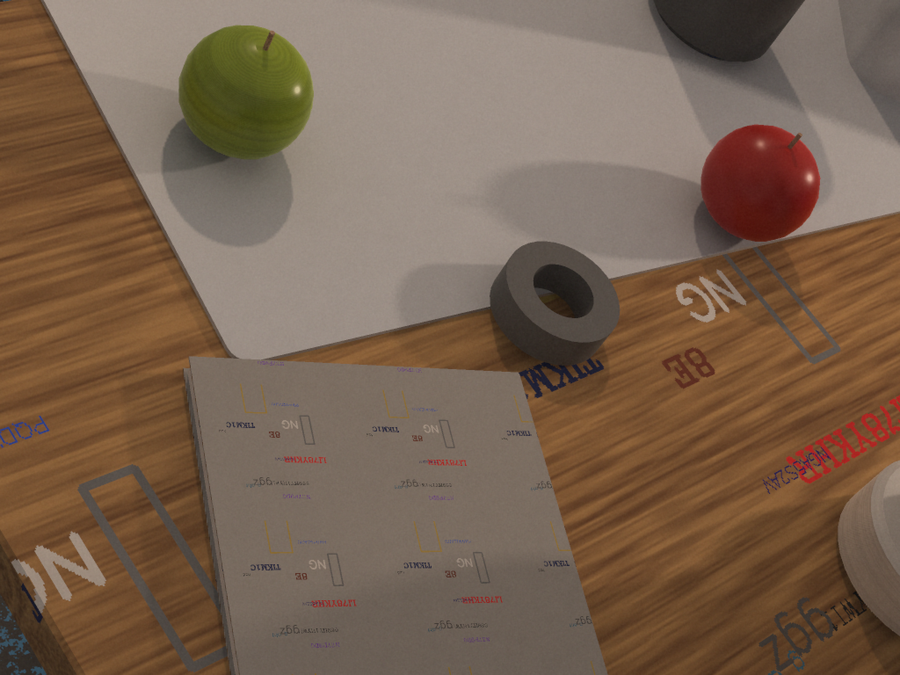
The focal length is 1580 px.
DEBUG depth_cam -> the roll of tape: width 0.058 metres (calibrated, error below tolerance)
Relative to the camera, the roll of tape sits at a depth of 0.731 metres.
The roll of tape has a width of 0.058 metres.
